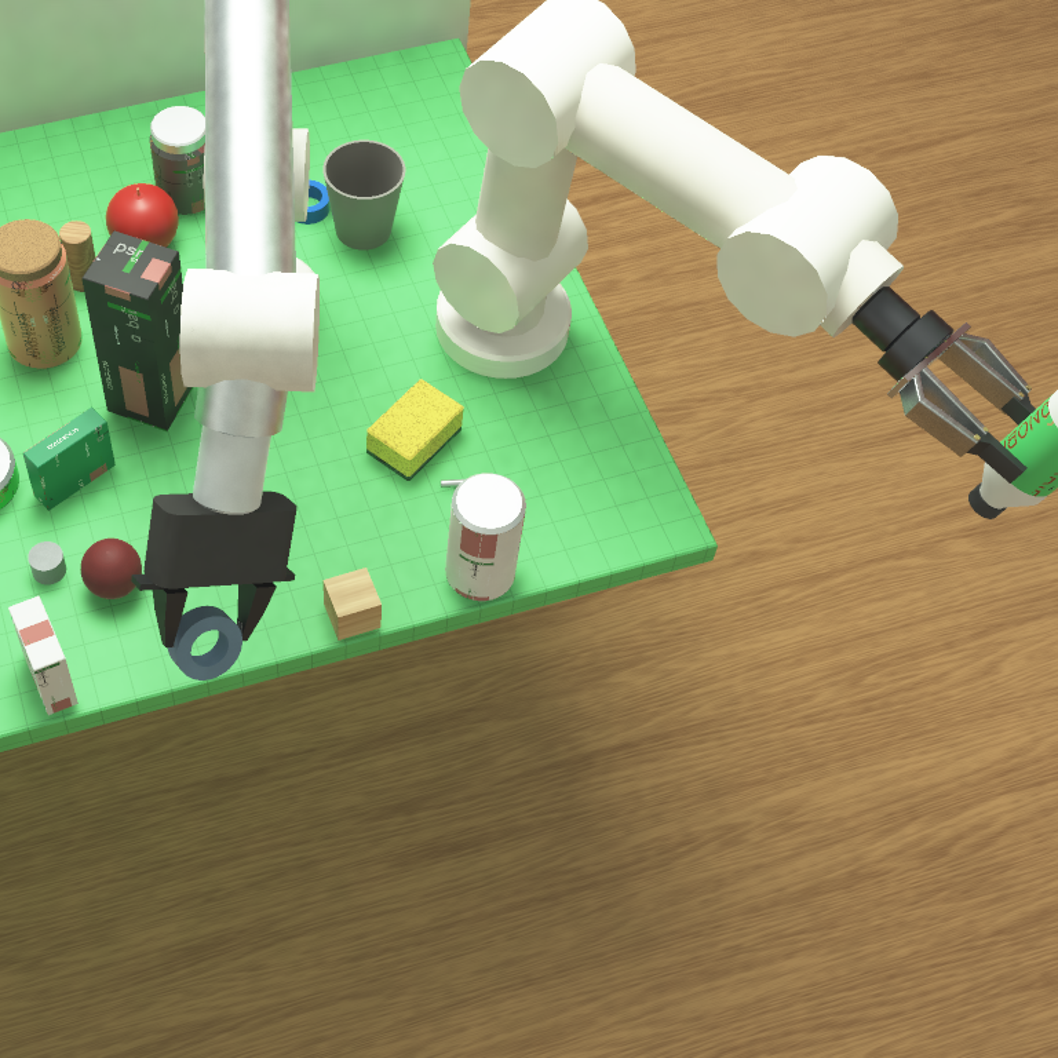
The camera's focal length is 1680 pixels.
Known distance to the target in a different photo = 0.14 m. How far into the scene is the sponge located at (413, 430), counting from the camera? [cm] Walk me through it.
Real size ≈ 9.3 cm
Edges: (380, 462), (447, 397)
Size in the image = √((447 − 380)² + (462 − 397)²) = 93 px
Distance = focal length × real size / size in the image = 1680 × 9.3 / 93 = 168.0 cm
